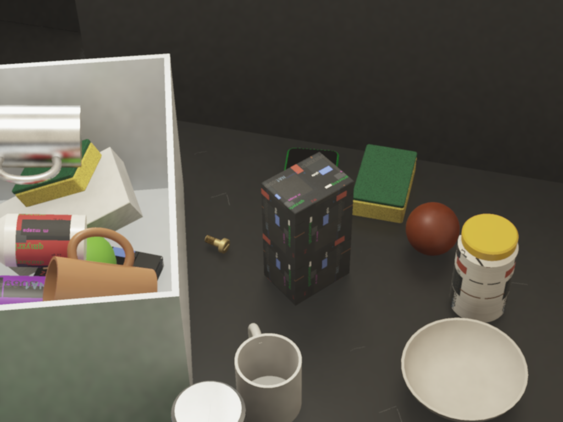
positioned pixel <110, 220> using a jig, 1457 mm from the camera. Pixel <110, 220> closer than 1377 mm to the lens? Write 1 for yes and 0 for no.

0

